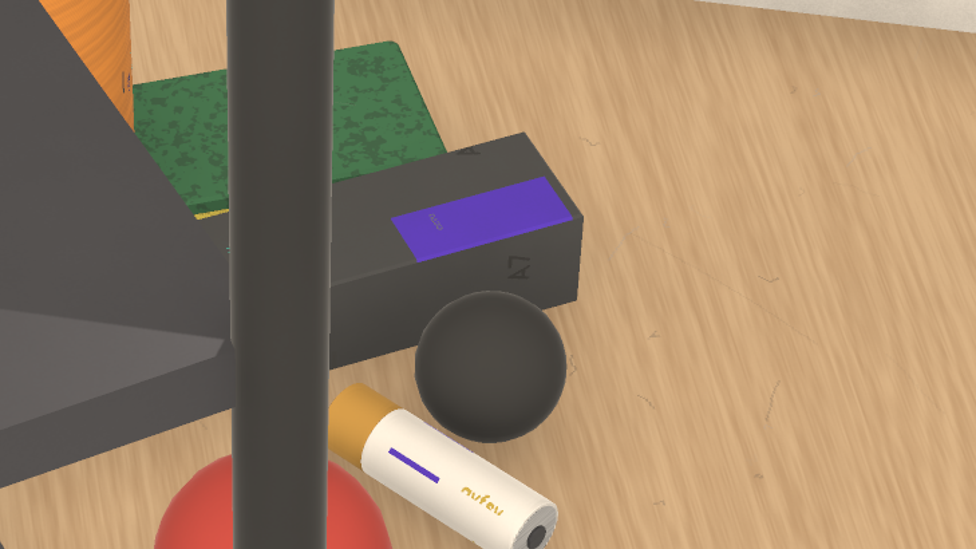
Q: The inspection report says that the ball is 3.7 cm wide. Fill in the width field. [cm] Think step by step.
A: True span = 3.7 cm (from the question)
No estimate is needed, so the answer is 3.7 cm.
